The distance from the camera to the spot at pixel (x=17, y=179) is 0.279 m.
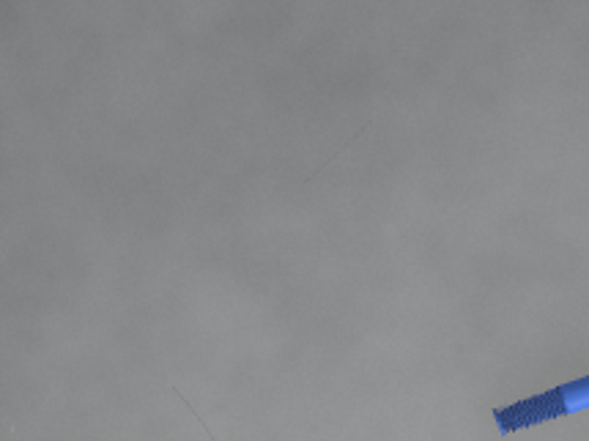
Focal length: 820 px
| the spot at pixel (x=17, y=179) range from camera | 0.279 m |
